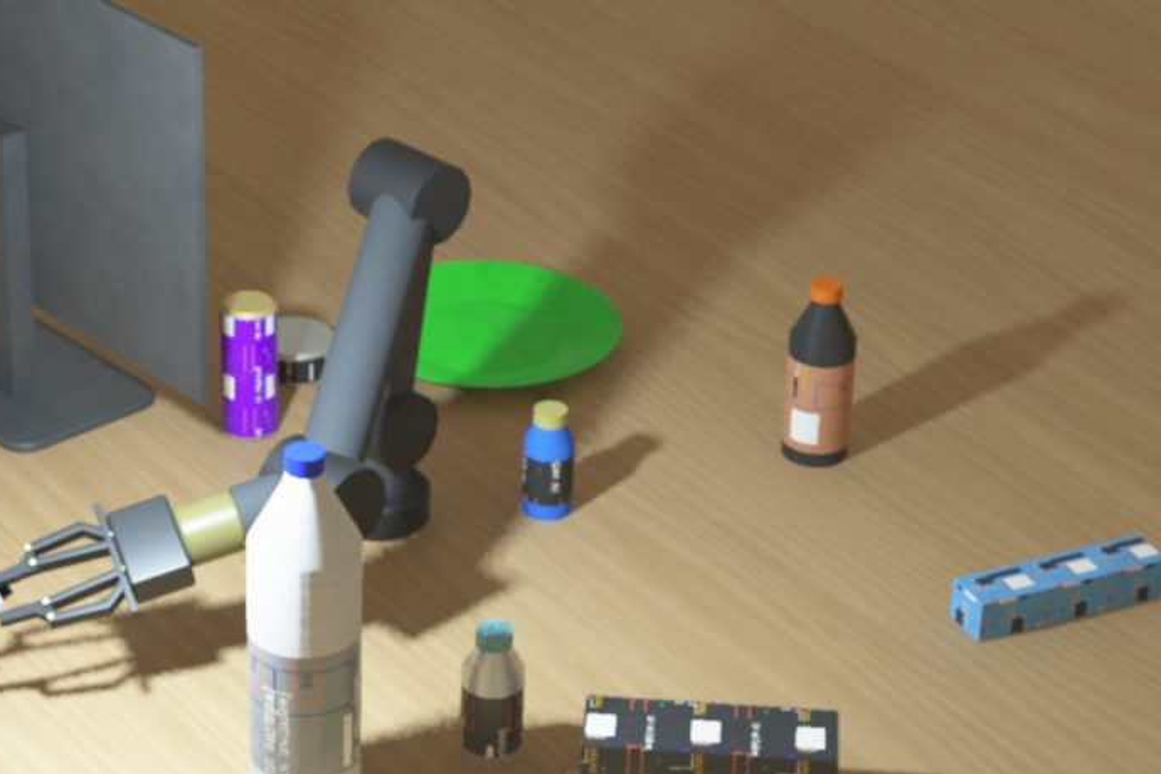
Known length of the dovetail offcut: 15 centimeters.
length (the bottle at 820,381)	18 centimeters
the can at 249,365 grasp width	5 centimeters
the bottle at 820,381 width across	6 centimeters
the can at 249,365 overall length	14 centimeters
